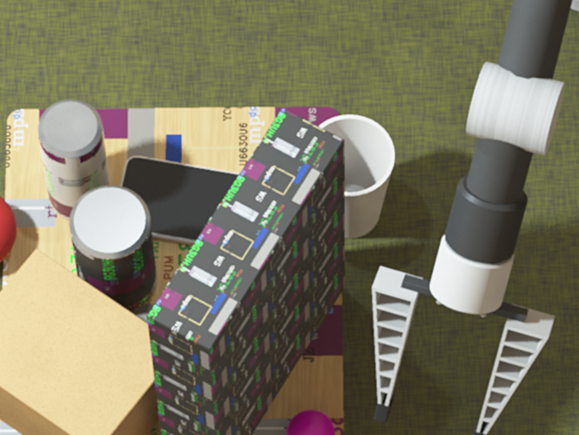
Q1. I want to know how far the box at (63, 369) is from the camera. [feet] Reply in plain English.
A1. In camera coordinates, the box at (63, 369) has a depth of 10.4 feet.

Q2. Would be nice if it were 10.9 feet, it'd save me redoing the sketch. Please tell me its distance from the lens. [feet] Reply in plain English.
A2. The camera is separated from the box at (63, 369) by 10.4 feet.

